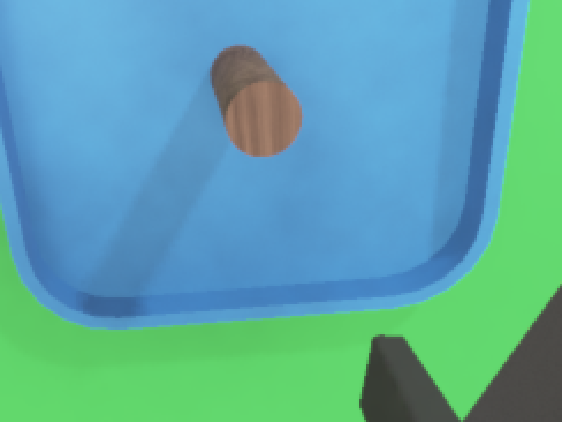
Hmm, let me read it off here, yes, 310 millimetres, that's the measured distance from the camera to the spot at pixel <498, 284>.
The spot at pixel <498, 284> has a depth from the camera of 310 millimetres.
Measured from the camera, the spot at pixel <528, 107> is 278 millimetres away.
